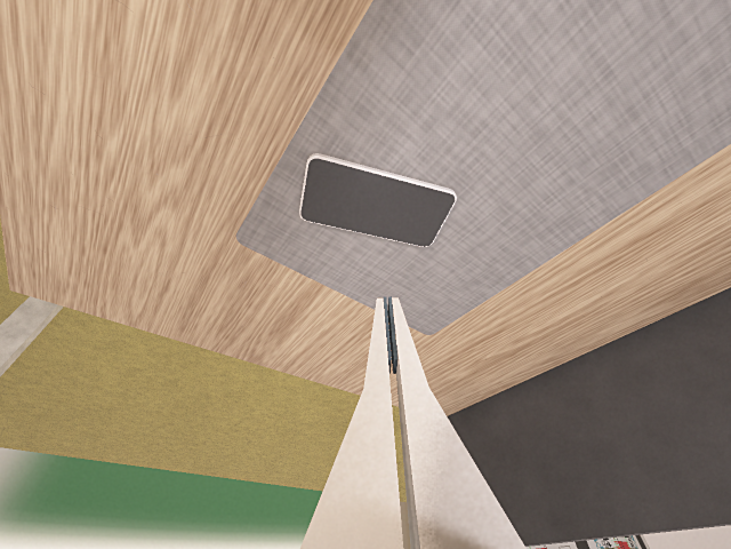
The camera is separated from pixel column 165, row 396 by 2212 millimetres.
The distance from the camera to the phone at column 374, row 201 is 318 millimetres.
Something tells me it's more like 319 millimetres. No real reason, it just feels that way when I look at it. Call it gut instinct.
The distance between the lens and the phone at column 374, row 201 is 318 millimetres.
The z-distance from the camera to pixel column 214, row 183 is 310 millimetres.
